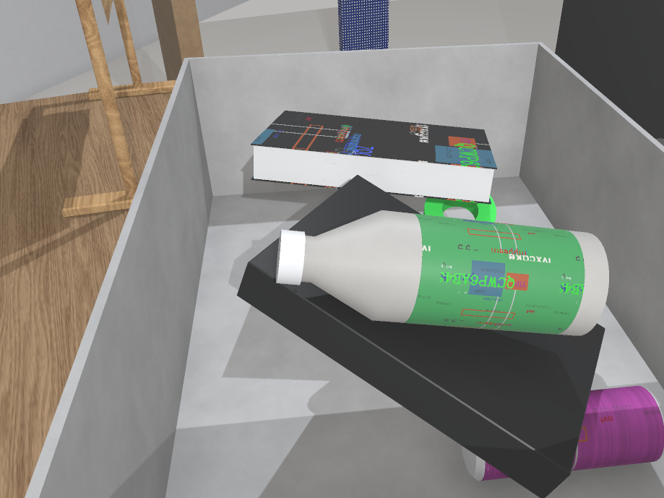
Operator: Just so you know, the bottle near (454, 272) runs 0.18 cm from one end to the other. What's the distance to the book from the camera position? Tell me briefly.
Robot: Estimated at 0.512m.
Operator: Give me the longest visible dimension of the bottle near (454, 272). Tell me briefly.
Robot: I think there's been a mix-up: it looks like 0.184m, not 0.18 cm.
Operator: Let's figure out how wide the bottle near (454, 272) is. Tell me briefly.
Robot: The bottle near (454, 272): about 0.061m.
